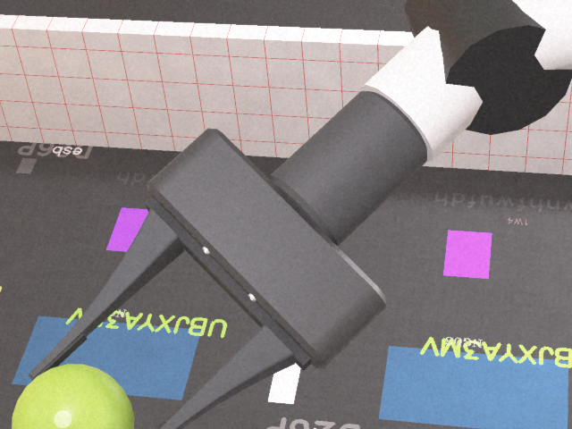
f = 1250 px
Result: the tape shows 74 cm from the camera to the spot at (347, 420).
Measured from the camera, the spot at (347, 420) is 74 cm away.
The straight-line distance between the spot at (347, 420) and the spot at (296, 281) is 28.9 cm.
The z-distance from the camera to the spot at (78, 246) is 85.9 cm.
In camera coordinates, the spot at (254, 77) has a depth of 85.8 cm.
